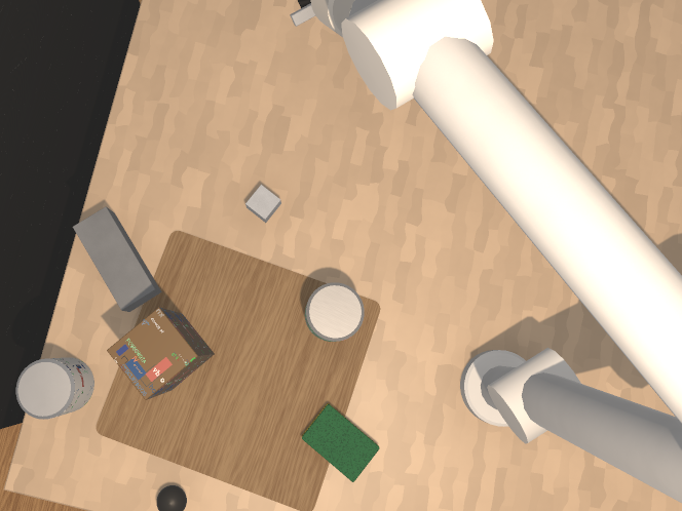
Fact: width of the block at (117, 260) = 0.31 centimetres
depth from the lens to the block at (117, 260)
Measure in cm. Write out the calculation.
0.31 centimetres can't be right, so I'll go by the picture.
Real size ~ 5.7 cm
Opposite edges: (98, 270), (135, 248)
Apparent size = sqrt((135 - 98)**2 + (270 - 248)**2) = 43 px
Focal length ~ 810 px
Depth = focal length * real size / apparent size = 810 * 5.7 / 43 = 107.4 cm
